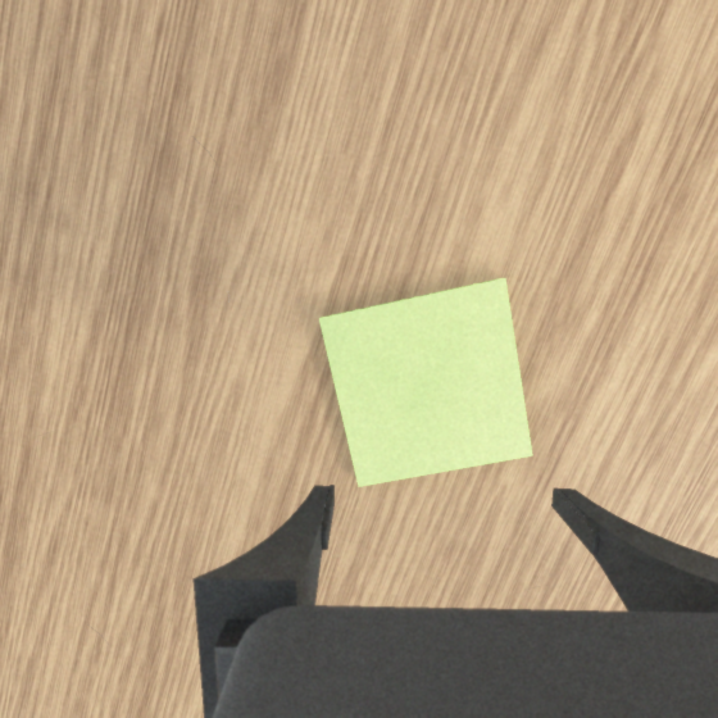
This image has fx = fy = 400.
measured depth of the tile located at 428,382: 17.6 cm.
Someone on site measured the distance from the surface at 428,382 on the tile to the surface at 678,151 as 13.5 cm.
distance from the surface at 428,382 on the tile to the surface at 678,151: 13.5 cm.
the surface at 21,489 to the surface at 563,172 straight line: 29.2 cm.
